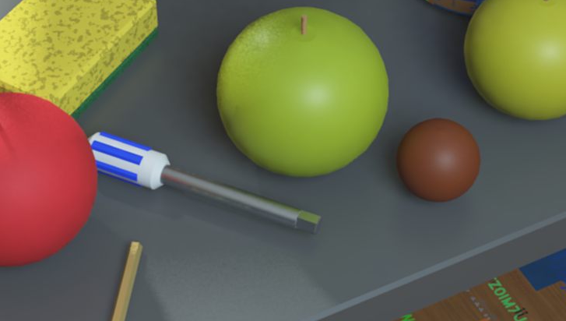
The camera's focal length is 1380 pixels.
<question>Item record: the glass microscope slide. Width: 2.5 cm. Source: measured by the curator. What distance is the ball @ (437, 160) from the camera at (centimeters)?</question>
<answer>63.2</answer>
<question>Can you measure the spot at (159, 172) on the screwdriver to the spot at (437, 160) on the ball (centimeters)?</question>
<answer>13.1</answer>
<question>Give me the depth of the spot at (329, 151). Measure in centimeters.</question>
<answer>63.1</answer>
